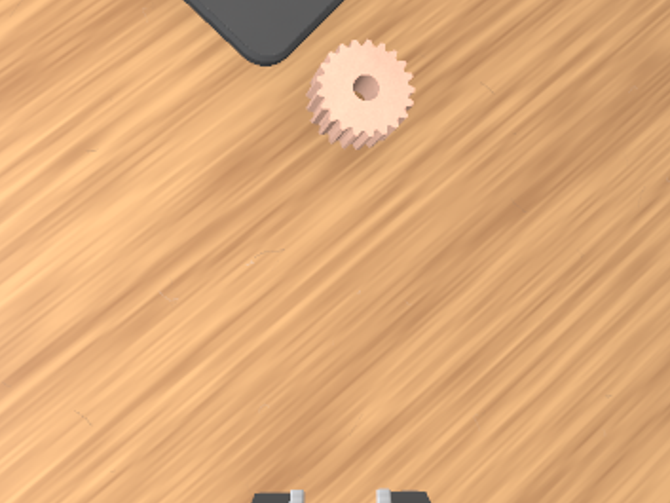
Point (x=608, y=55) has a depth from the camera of 14.9 inches.
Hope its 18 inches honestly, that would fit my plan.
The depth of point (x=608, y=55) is 14.9 inches.
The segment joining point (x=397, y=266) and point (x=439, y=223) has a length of 0.9 inches.
